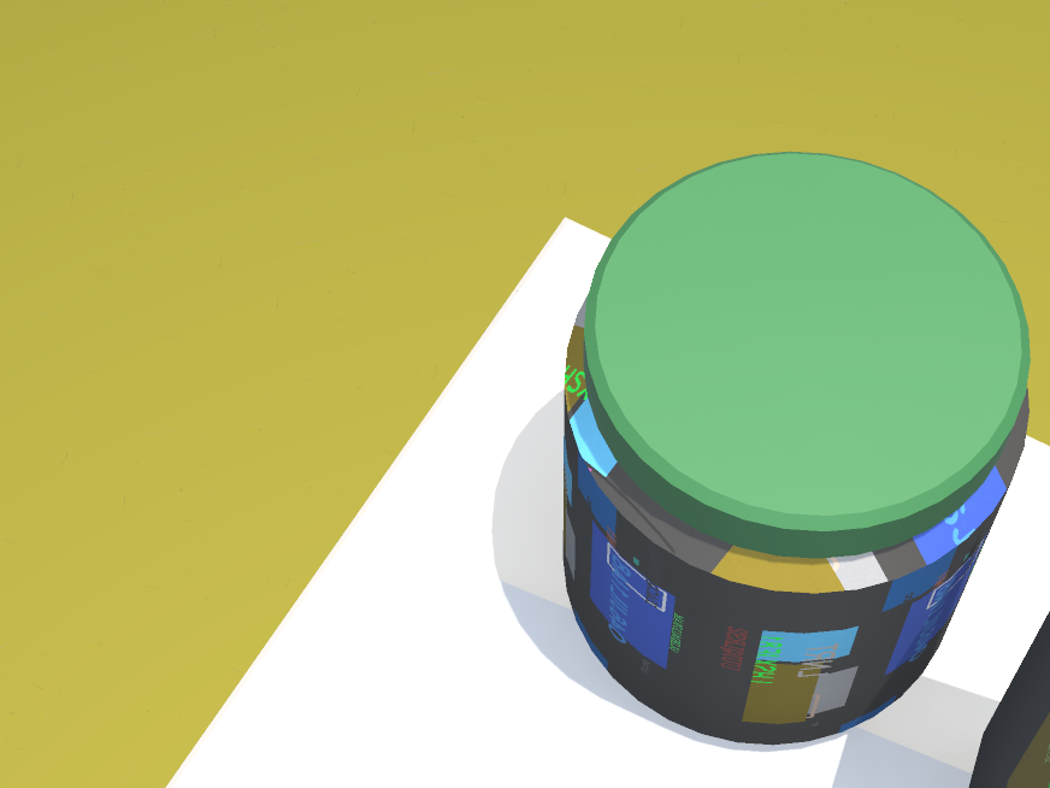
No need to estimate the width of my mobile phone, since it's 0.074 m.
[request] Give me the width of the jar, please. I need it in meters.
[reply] 0.085
